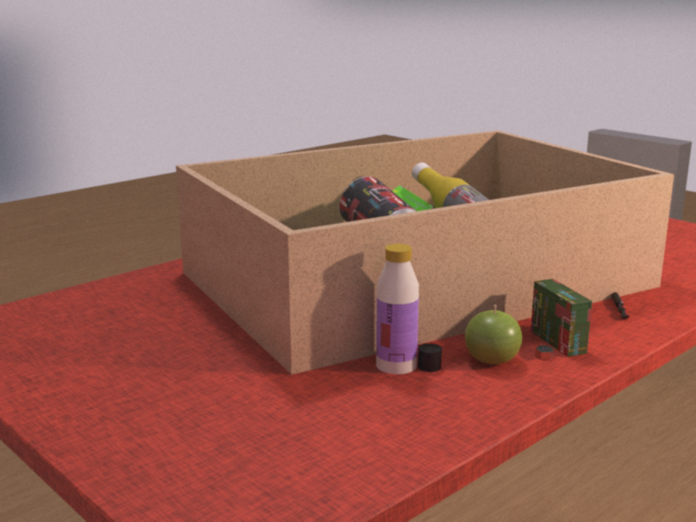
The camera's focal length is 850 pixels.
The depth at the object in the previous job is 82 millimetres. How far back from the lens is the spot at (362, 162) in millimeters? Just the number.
1406

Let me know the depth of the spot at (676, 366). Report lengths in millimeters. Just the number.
3143

